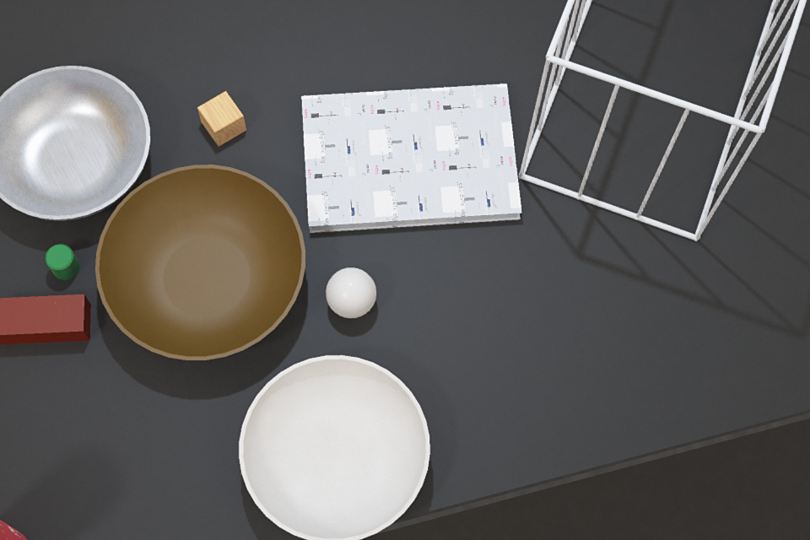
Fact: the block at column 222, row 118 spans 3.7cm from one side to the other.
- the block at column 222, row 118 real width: 3.7cm
